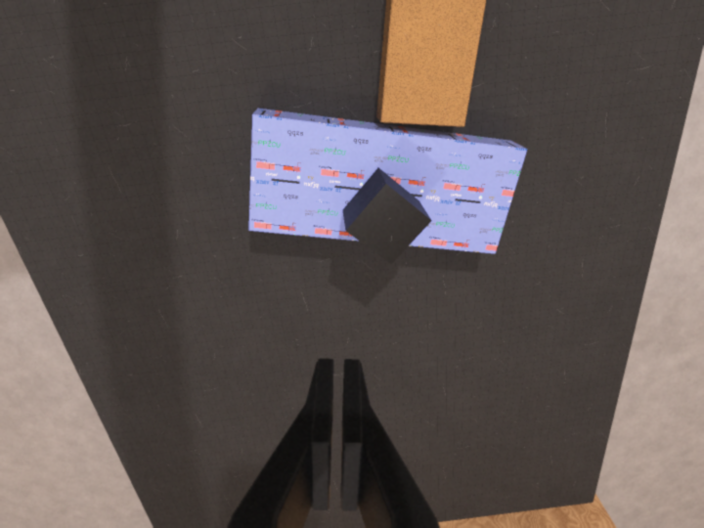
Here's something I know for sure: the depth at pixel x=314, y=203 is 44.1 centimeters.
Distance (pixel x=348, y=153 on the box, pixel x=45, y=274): 37.3 centimeters
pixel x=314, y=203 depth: 44.1 centimeters
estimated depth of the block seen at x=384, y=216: 39.3 centimeters
